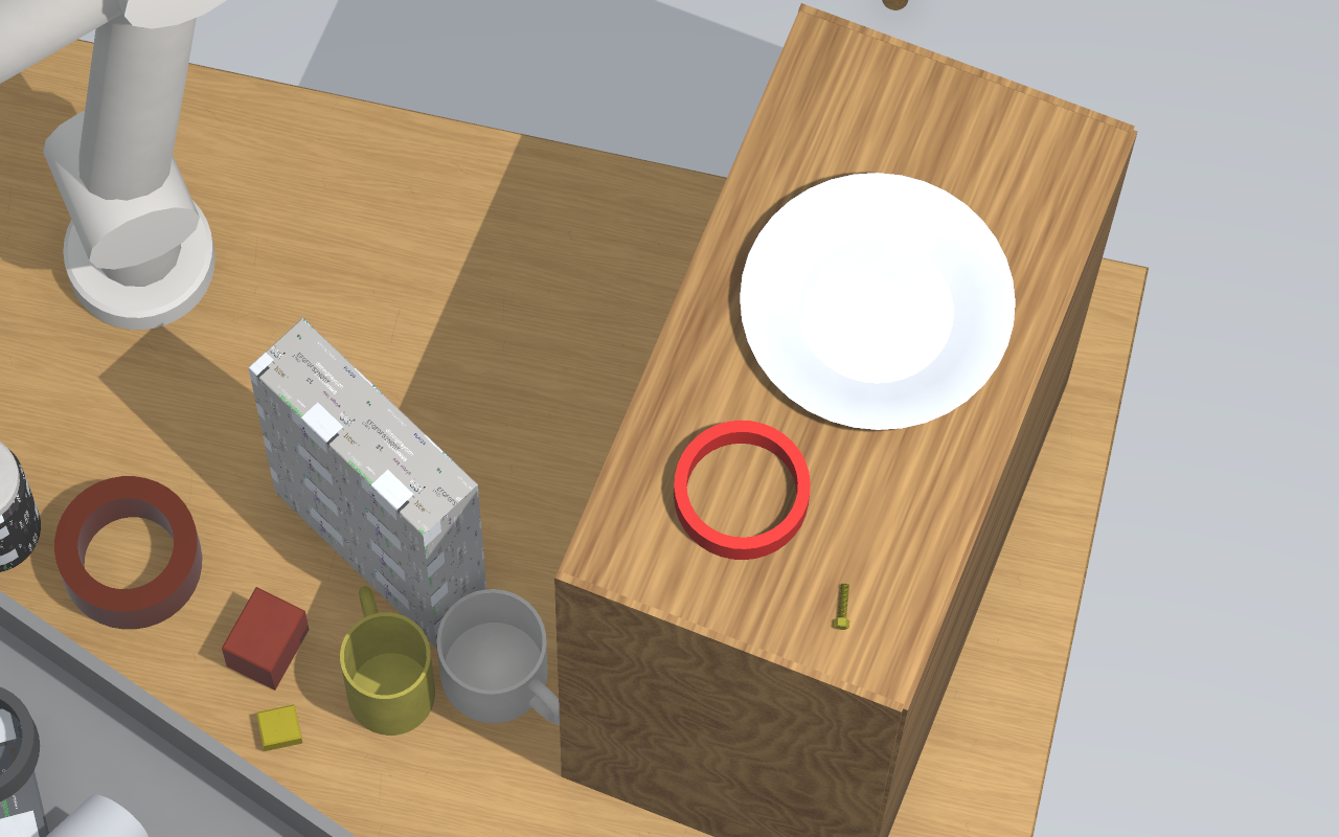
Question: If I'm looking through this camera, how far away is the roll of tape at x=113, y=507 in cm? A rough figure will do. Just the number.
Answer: 360

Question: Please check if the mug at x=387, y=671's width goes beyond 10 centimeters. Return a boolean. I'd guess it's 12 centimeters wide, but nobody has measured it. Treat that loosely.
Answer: false

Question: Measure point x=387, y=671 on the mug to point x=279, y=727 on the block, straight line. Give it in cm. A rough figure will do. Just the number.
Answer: 10

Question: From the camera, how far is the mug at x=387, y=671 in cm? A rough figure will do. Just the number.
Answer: 358

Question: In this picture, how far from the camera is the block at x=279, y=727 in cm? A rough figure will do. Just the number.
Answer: 355

